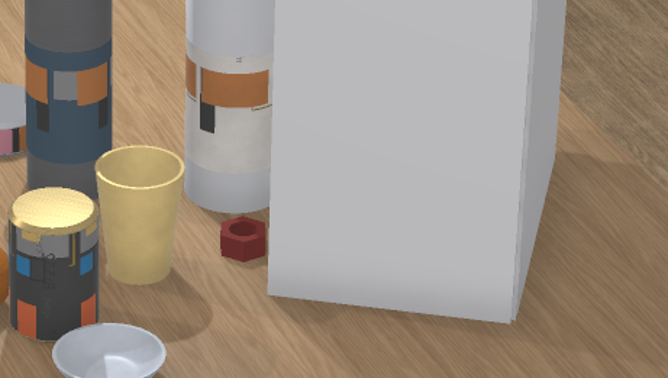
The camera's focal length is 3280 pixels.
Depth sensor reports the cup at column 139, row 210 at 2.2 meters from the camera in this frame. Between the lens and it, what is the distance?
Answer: 2.2 meters
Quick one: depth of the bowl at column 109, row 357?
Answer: 2.15 meters
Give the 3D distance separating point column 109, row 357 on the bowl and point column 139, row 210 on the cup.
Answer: 0.11 meters
